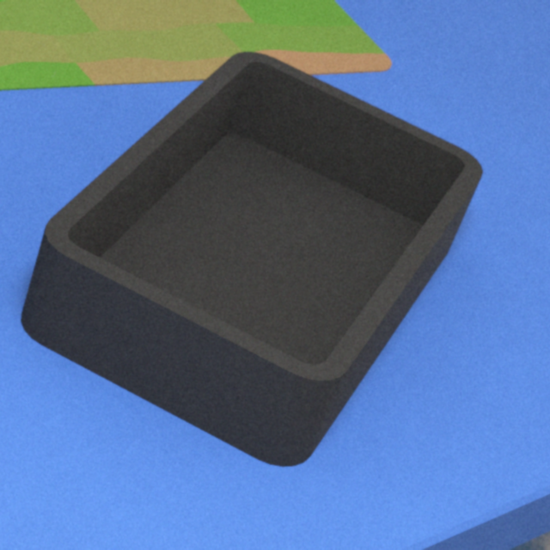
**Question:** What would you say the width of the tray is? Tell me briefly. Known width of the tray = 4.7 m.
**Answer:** About 4.7 inches, going by the photo. Is 4.7 m a typo?

